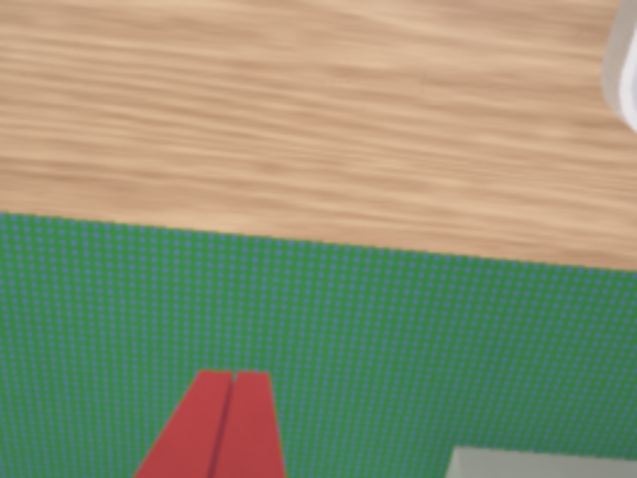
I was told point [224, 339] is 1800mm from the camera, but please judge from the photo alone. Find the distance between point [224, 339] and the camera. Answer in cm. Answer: 137.1
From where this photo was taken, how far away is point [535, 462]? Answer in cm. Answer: 153.7
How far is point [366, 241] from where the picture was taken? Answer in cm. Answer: 35
